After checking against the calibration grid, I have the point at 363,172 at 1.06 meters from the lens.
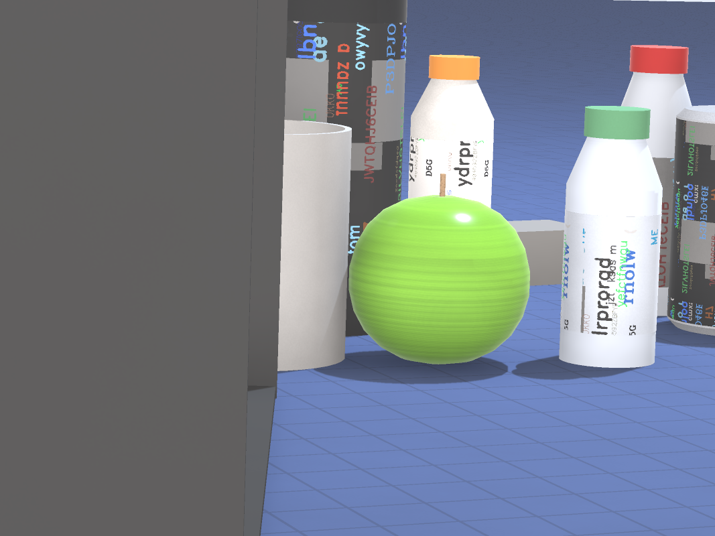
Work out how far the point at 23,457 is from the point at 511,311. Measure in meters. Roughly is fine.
0.49 meters

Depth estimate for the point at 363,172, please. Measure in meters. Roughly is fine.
1.06 meters

